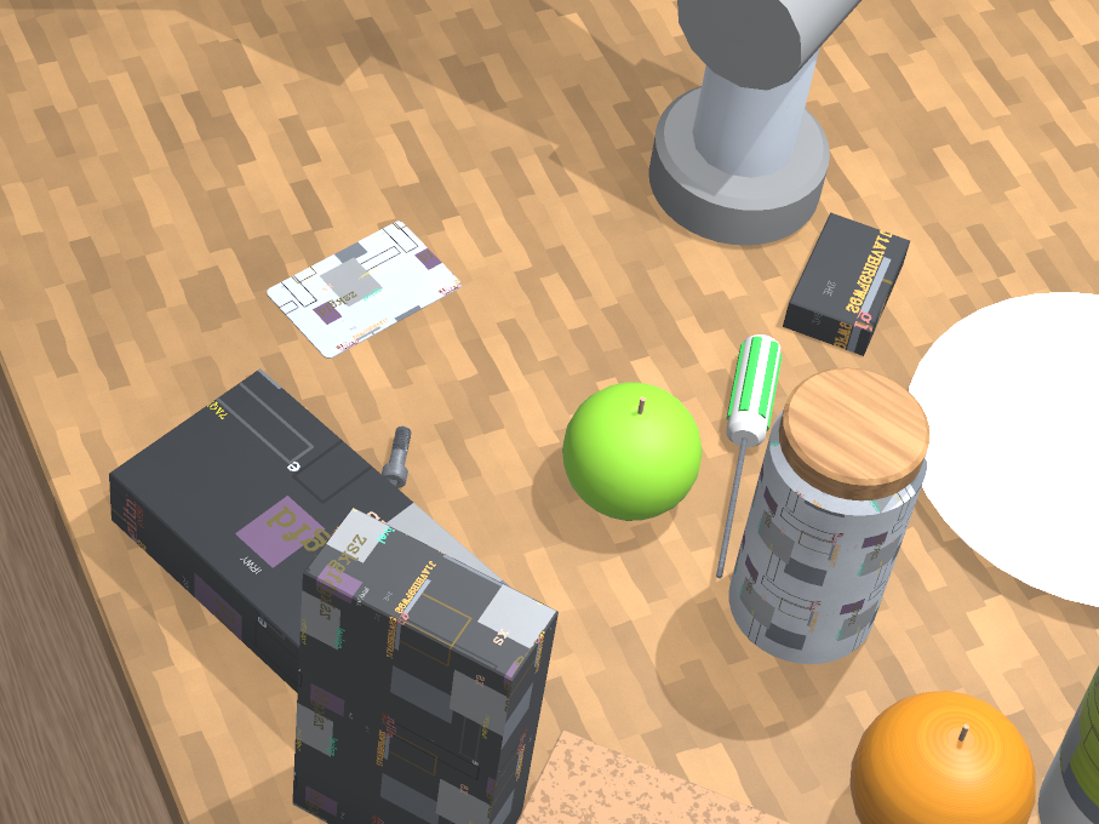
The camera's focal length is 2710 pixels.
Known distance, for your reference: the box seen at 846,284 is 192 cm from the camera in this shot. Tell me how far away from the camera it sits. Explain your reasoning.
Depth = 192.0 cm (given)
Answer: 192.0 cm
